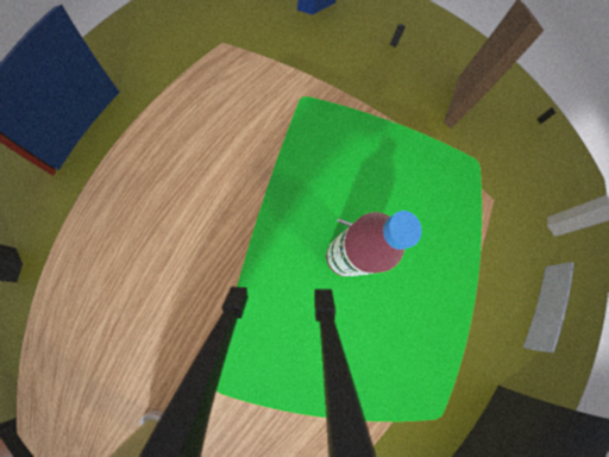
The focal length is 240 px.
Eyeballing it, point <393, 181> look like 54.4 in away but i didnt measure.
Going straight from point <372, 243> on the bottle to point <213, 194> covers 11.3 in.
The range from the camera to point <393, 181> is 16.4 in.
